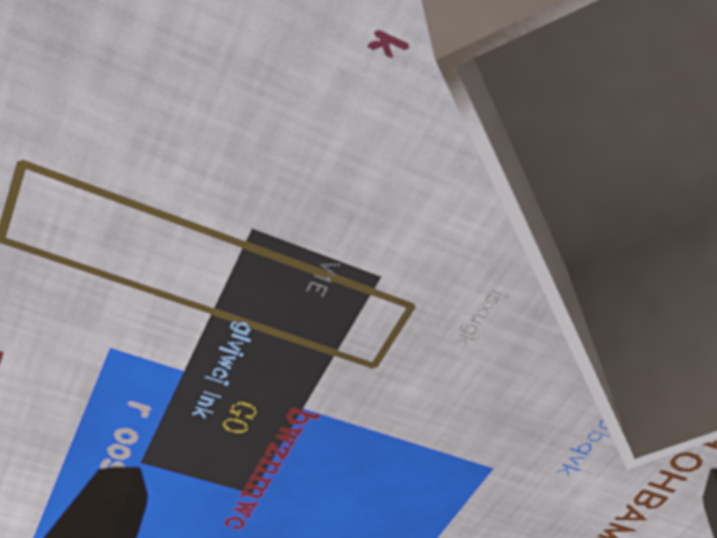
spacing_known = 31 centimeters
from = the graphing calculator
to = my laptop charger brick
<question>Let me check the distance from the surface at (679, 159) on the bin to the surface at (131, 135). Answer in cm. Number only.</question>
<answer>16.9</answer>
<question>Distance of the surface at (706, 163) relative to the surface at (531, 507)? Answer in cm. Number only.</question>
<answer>17.1</answer>
